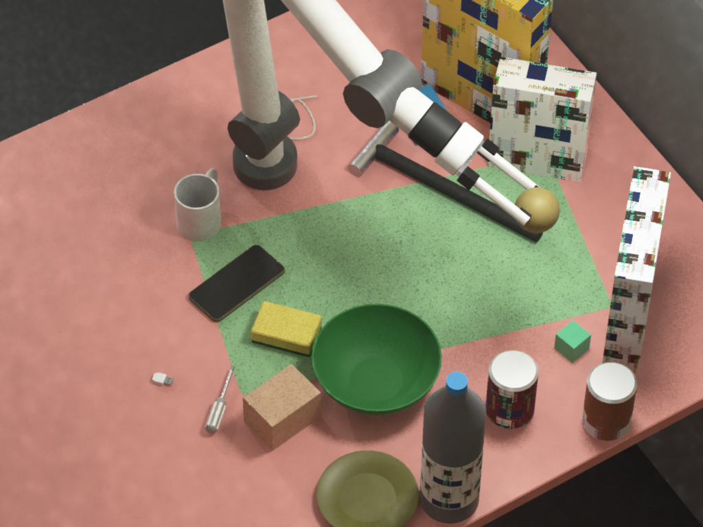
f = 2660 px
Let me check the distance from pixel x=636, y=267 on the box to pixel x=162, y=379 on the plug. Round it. Roughly 75 cm in a straight line.
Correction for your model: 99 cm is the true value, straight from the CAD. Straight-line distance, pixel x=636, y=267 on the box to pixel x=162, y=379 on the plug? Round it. It comes to 99 cm.
